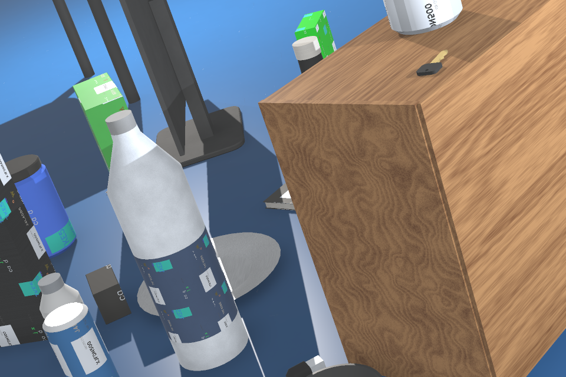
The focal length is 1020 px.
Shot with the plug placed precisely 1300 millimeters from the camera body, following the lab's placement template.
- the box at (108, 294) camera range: 1605 millimeters
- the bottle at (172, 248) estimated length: 379 millimeters
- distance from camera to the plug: 1300 millimeters
